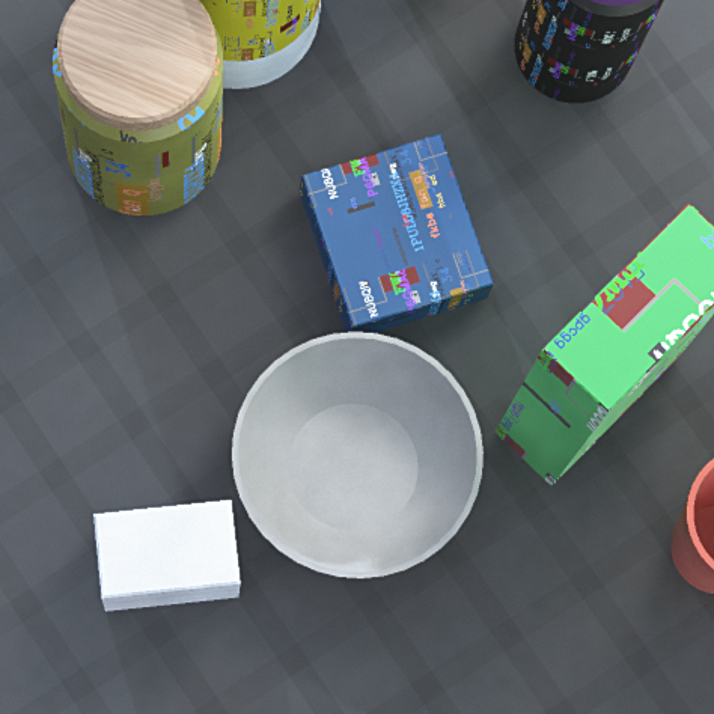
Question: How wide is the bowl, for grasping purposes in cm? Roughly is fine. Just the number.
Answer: 12

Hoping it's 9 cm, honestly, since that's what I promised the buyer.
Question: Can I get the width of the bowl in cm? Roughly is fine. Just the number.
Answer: 12

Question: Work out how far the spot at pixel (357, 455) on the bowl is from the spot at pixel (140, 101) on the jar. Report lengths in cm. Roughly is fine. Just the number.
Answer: 22

